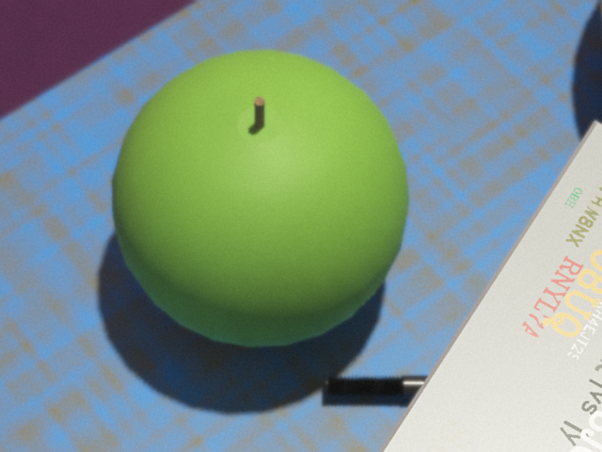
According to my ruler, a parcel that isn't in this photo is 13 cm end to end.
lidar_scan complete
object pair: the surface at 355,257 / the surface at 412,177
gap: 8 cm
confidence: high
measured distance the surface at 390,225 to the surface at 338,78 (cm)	4
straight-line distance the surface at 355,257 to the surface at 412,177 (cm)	8
